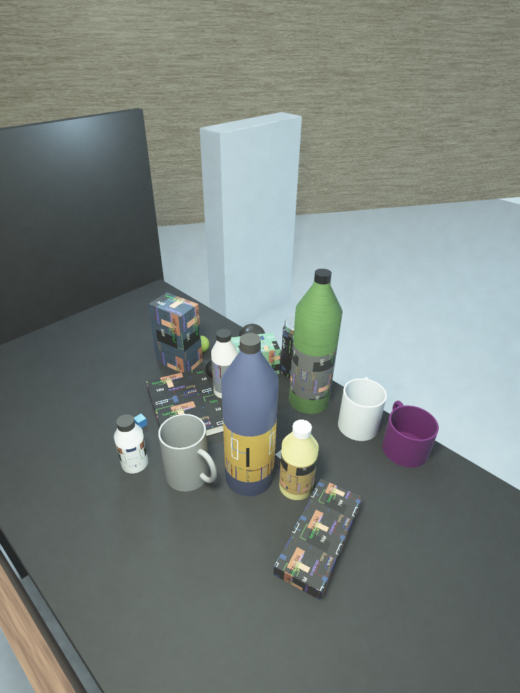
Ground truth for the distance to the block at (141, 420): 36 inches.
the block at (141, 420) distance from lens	36 inches
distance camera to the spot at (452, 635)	25 inches
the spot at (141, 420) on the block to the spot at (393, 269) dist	112 inches
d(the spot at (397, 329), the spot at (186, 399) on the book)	81 inches
